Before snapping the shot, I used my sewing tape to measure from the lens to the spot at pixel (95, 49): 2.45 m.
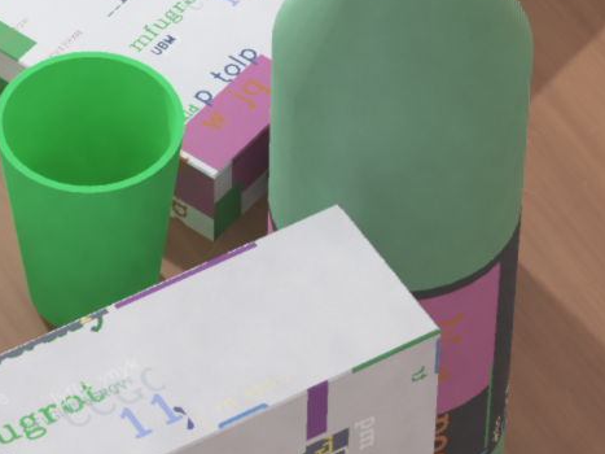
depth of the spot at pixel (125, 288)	2.37 m
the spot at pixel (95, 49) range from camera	2.45 m
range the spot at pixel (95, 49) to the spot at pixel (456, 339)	0.33 m
